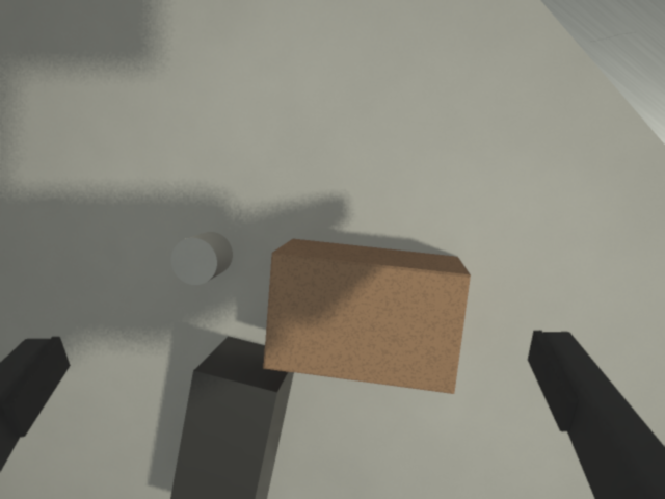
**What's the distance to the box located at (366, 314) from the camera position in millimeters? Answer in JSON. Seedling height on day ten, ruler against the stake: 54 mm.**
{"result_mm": 175}

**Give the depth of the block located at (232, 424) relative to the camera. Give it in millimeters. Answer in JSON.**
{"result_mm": 186}

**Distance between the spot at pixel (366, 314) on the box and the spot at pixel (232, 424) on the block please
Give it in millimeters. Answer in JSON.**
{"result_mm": 62}

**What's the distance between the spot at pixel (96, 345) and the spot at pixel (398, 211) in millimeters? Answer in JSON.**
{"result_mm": 143}

